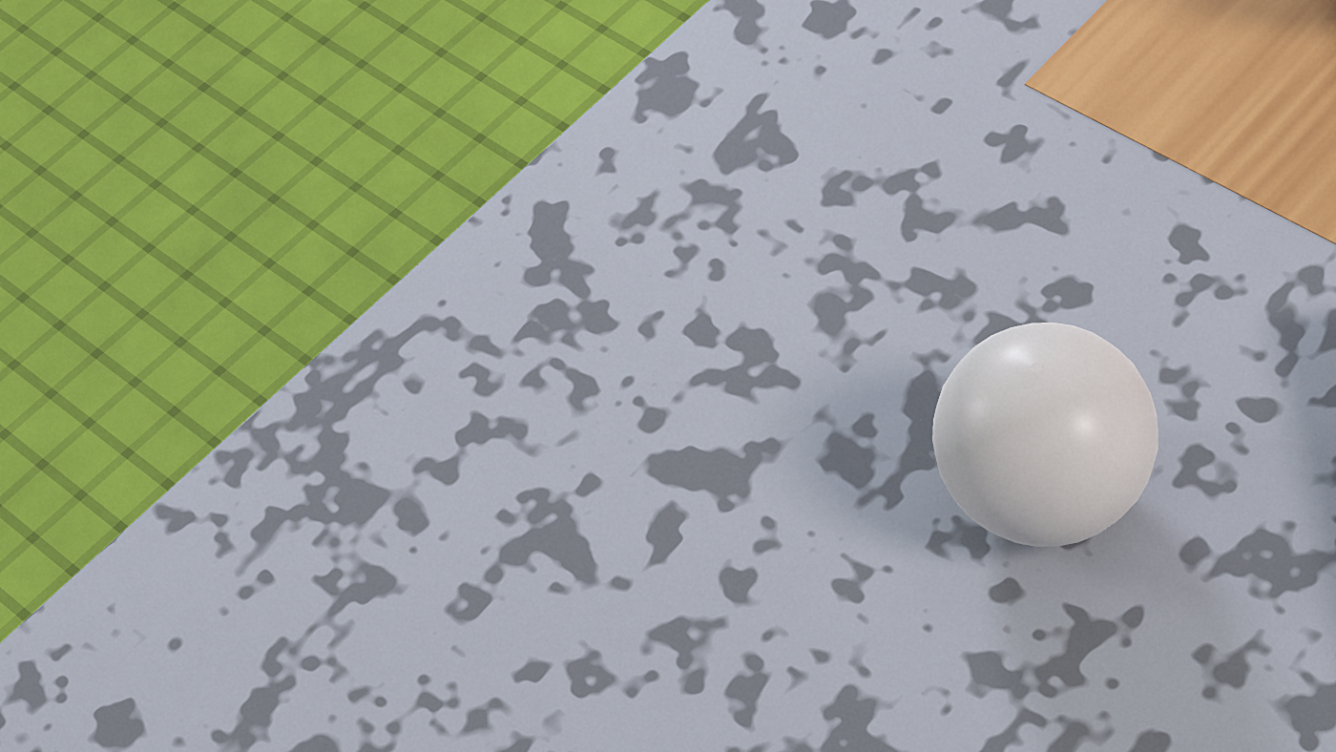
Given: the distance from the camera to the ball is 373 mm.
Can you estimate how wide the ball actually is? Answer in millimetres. approx. 29 mm
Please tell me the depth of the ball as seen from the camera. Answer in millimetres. 373 mm
